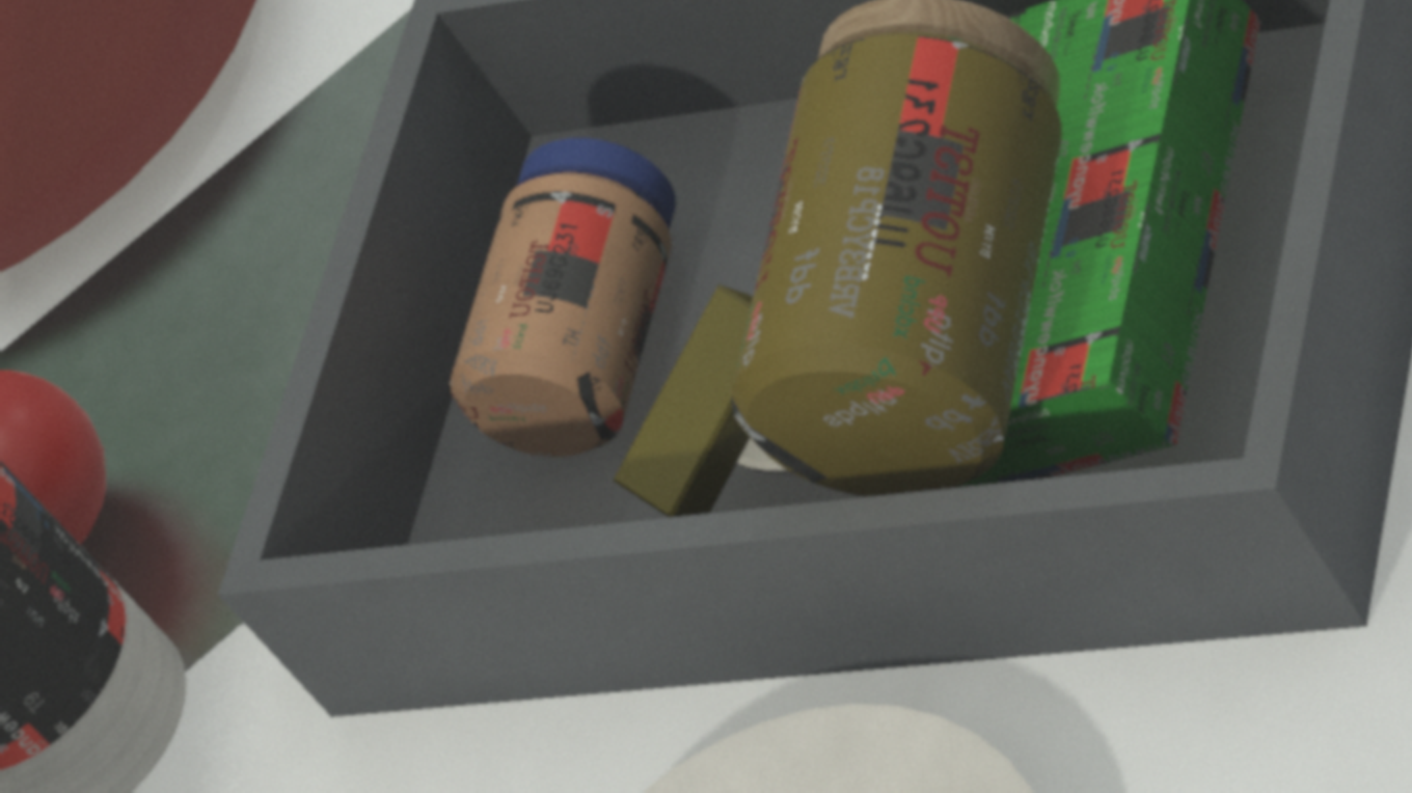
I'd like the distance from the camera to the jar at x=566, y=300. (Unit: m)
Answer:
1.75
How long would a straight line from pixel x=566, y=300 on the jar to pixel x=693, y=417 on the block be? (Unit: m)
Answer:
0.08
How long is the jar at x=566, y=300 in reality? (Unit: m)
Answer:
0.11
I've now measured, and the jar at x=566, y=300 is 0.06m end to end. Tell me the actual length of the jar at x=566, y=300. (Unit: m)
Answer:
0.06
